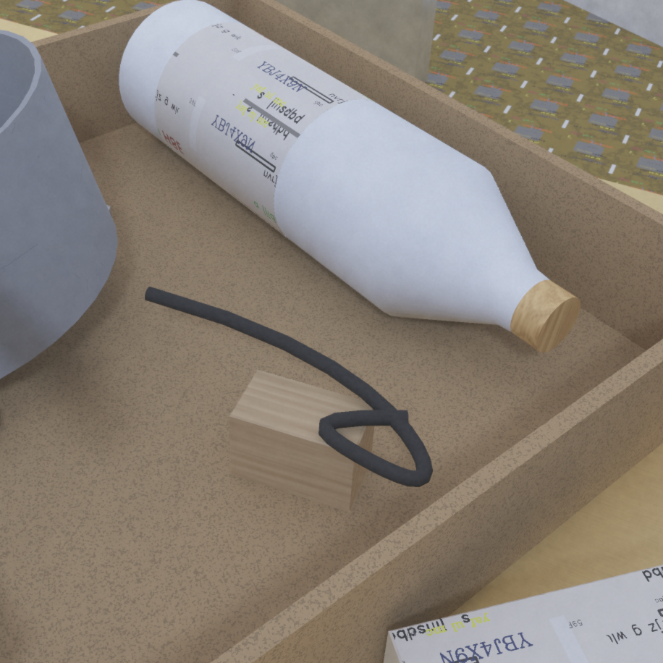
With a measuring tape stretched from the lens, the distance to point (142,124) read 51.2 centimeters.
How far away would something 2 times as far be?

102.4 centimeters

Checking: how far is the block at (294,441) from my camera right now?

33.8 centimeters

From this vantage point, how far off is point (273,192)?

43 centimeters

